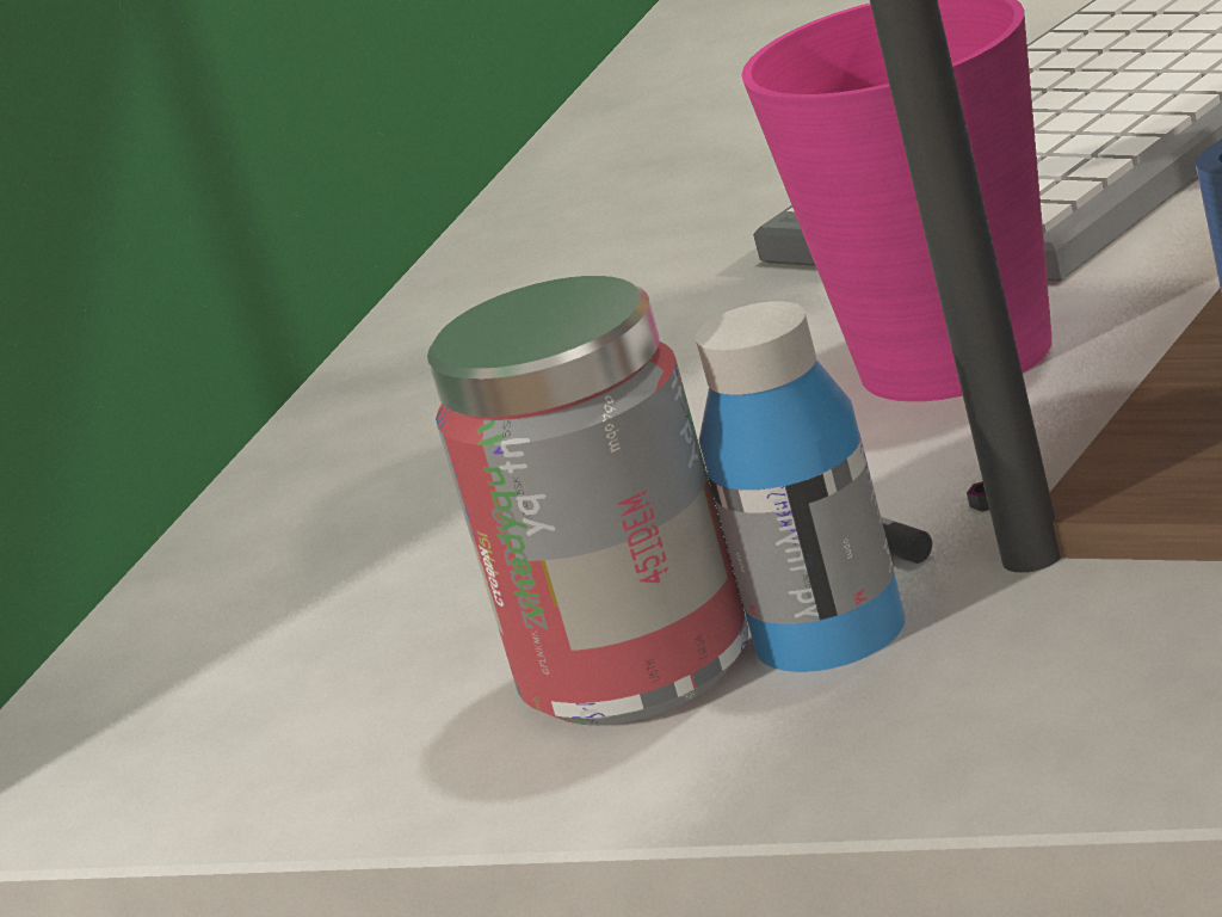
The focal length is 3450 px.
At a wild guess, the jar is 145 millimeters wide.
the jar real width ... 65 millimeters.
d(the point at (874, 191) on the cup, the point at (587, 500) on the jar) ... 187 millimeters.
